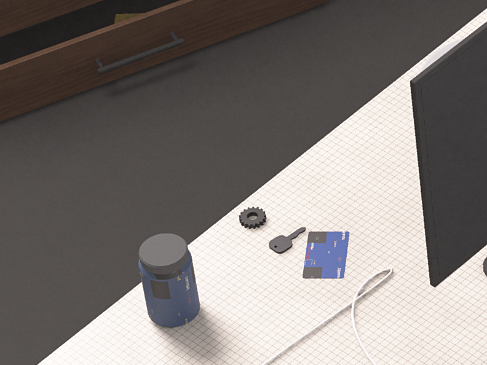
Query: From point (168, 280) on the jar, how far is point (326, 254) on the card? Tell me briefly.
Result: Going straight from point (168, 280) on the jar to point (326, 254) on the card covers 0.8ft.
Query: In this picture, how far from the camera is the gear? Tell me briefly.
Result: The distance from the camera to the gear is 13.5ft.
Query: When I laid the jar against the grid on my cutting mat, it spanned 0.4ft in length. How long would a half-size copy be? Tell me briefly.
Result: That would be 0.2ft.
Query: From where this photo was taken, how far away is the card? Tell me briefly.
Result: The z-distance from the camera to the card is 13.4ft.
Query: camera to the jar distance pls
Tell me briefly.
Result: The jar has a depth from the camera of 12.9ft.
